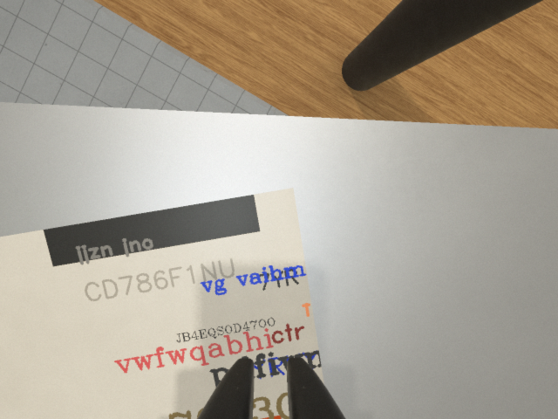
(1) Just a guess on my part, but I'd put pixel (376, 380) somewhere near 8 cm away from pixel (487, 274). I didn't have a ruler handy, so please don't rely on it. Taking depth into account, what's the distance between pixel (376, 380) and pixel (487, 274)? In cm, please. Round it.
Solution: 7 cm
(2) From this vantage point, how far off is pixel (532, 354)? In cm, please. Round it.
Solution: 18 cm
